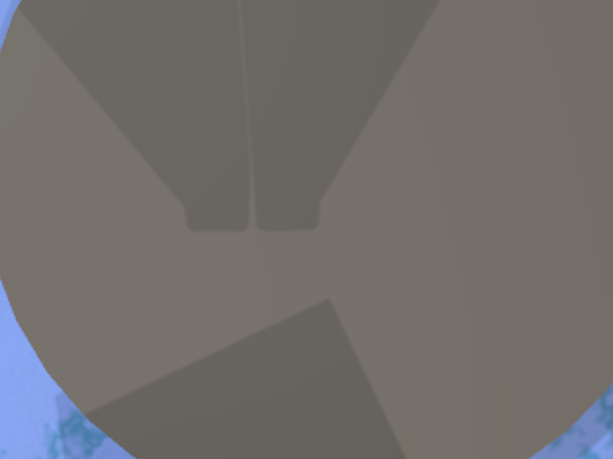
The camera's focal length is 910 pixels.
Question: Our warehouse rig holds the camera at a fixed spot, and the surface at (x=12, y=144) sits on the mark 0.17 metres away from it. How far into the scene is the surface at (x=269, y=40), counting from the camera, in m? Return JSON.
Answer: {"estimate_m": 0.17}

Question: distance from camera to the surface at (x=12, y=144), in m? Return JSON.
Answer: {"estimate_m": 0.17}

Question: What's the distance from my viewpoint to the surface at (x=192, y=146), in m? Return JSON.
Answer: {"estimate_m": 0.172}

